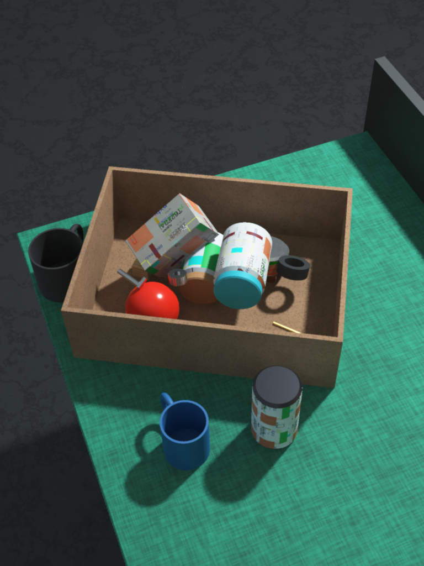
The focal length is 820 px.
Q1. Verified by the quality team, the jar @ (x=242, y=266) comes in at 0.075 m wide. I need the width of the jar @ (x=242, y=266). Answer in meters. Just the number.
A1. 0.075

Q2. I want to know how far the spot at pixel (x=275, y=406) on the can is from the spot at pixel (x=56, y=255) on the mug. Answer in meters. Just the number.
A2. 0.498

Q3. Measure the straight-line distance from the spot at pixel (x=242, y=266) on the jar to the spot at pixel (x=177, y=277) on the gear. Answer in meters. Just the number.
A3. 0.119

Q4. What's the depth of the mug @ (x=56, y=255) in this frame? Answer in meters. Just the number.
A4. 1.361

